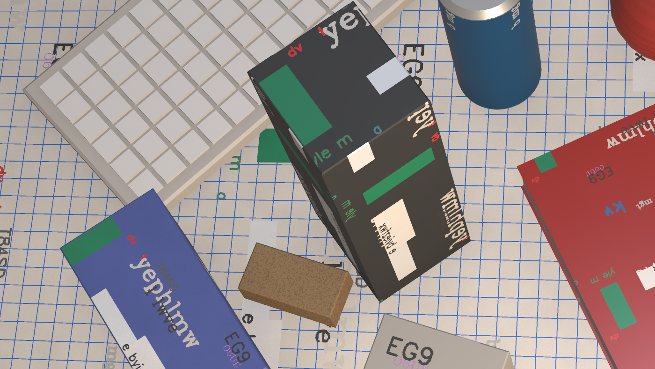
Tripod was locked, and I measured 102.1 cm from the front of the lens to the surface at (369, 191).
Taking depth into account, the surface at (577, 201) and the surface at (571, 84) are 9.7 cm apart.
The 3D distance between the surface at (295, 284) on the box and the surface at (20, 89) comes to 24.4 cm.
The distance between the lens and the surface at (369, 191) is 102.1 cm.
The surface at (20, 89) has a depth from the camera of 125.9 cm.
